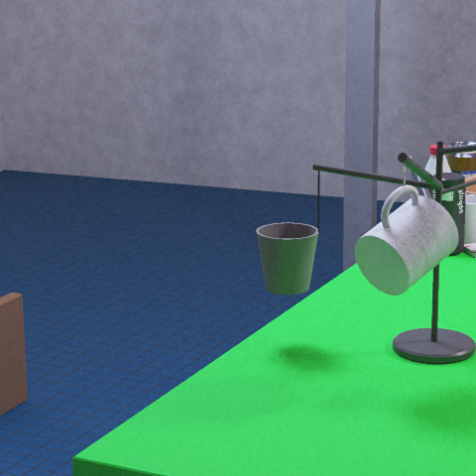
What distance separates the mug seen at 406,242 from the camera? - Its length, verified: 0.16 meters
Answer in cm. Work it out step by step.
Actual size ≈ 16.0 cm (from the question)
Opposite edges: (365, 278), (440, 204)
Size in the image = √((440 - 365)² + (278 - 204)²) = 105 px
Focal length ≈ 1410 px
Depth = focal length × actual size / size in the image = 1410 × 16.0 / 105 = 214.9 cm
